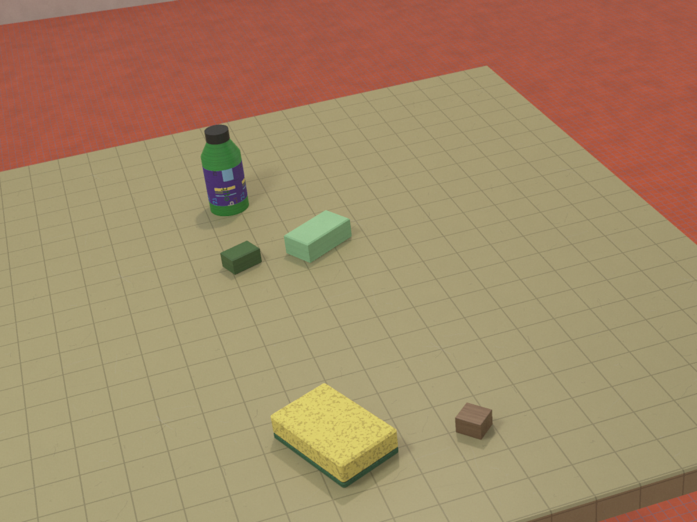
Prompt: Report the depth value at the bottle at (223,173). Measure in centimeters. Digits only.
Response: 142.5

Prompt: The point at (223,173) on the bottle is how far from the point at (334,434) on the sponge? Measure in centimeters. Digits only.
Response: 49.1

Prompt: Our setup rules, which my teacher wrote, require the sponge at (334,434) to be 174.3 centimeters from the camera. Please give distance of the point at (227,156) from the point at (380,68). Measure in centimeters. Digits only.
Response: 220.8

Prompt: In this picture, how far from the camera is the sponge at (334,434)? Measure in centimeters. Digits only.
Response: 103.6

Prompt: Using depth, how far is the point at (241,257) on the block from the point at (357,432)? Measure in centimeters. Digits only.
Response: 35.9

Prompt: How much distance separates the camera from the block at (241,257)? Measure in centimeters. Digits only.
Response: 133

